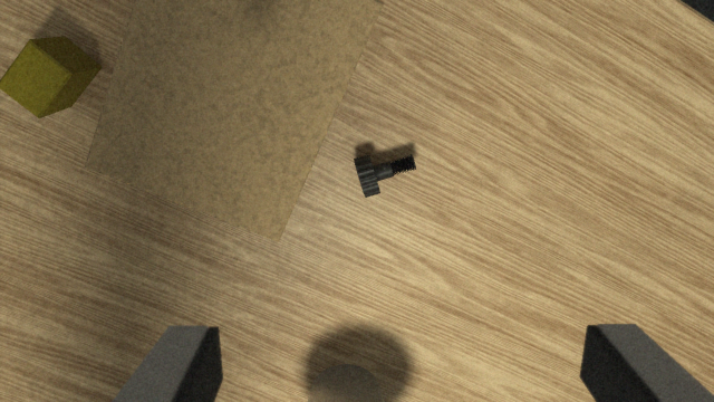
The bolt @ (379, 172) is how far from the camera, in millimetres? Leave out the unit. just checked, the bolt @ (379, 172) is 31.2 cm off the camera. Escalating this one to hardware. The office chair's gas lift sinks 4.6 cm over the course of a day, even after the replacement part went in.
312

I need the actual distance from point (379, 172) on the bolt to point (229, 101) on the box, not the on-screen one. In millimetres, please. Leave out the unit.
109

